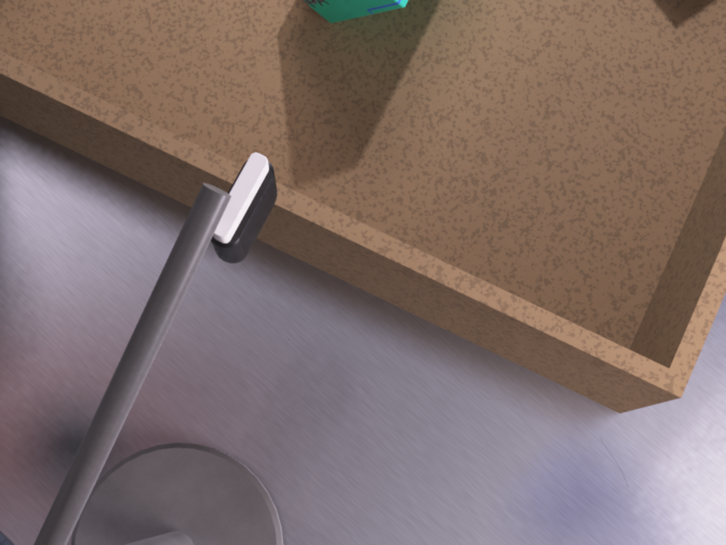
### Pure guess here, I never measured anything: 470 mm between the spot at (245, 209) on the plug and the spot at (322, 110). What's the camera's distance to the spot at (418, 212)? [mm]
646 mm

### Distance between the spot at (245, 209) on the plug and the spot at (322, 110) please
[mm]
354 mm

